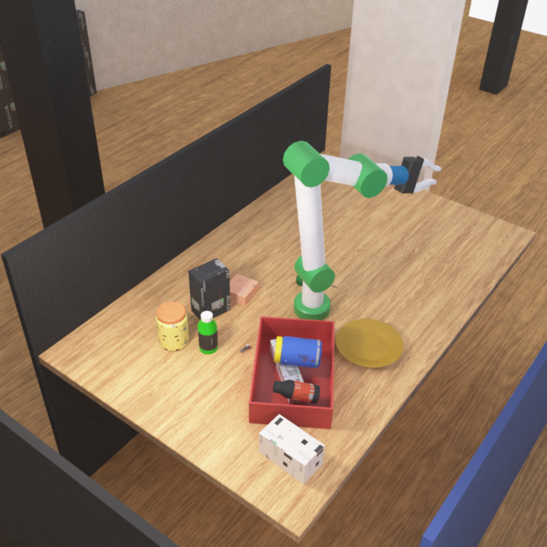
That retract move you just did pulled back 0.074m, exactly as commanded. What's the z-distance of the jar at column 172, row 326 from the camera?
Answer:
about 1.84m
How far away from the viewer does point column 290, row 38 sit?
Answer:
about 5.1m
